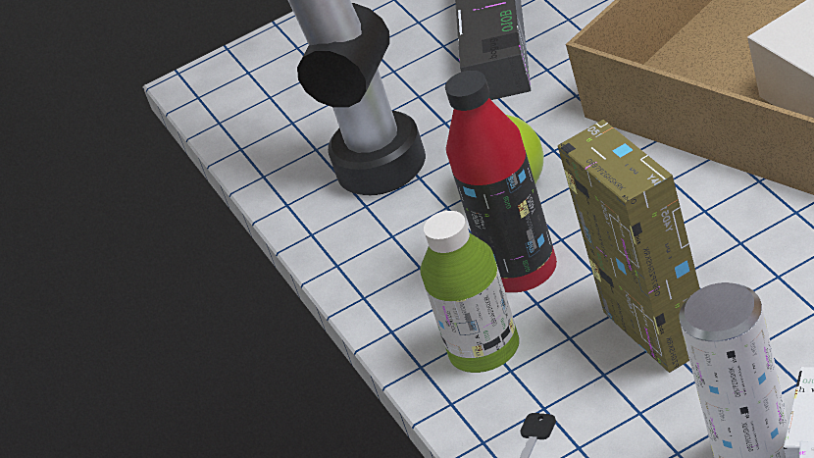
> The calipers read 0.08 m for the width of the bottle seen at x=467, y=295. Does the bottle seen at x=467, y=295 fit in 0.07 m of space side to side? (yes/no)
No
